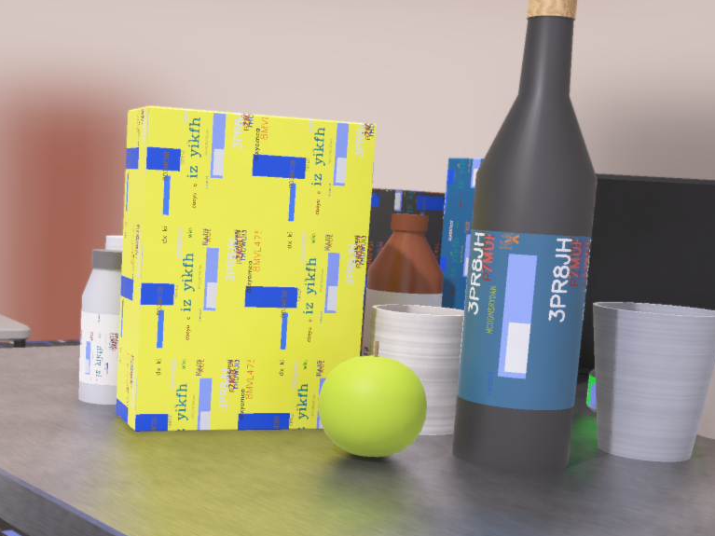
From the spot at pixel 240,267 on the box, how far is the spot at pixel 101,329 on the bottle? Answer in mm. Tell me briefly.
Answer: 137 mm or so.
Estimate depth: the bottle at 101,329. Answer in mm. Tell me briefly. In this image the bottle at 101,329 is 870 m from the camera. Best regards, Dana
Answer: I think there's been a mix-up: it looks like 866 mm, not 870 m.
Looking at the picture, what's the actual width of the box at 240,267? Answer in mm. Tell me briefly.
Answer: It's about 172 mm across.
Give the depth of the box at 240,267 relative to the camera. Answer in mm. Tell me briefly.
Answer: I'd estimate 788 mm.
